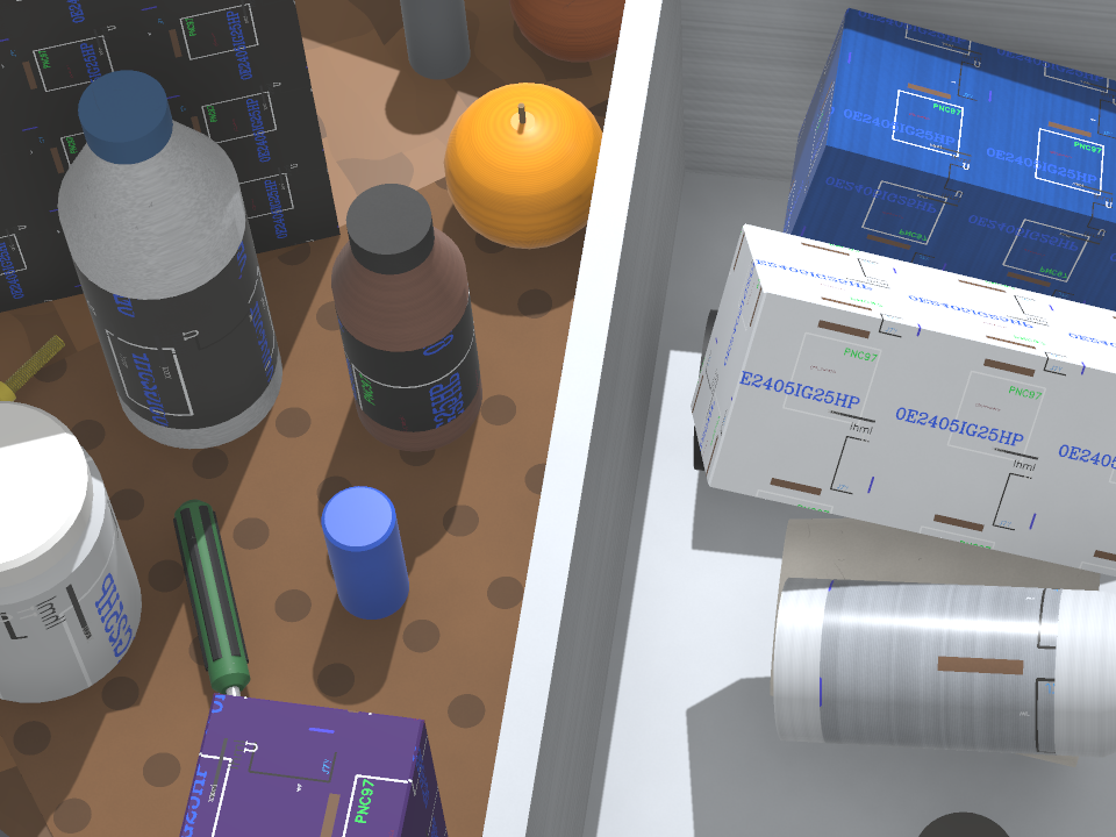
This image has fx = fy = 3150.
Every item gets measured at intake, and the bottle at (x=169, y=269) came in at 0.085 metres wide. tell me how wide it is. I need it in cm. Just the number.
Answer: 8.5
